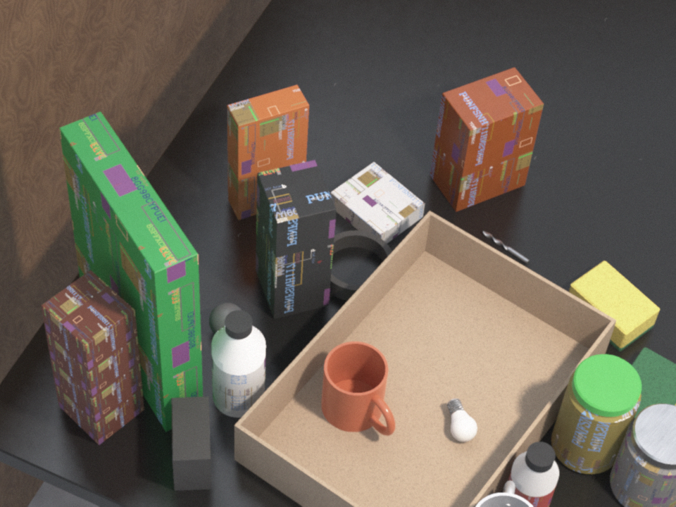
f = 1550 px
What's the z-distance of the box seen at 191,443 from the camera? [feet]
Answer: around 5.5 feet
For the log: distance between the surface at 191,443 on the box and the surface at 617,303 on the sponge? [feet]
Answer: around 1.8 feet
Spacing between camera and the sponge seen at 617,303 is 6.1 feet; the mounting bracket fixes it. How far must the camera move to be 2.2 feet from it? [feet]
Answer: 3.9 feet
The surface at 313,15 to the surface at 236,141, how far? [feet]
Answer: around 1.3 feet
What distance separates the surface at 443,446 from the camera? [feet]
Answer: around 5.8 feet
